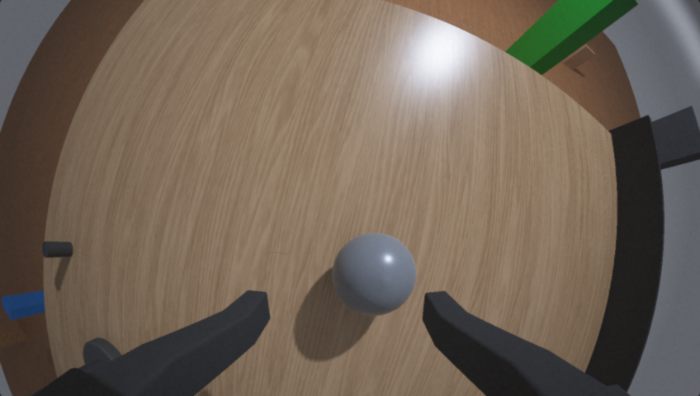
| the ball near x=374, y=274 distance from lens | 15.9 cm |
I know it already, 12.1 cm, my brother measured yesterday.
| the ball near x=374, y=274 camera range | 12.1 cm |
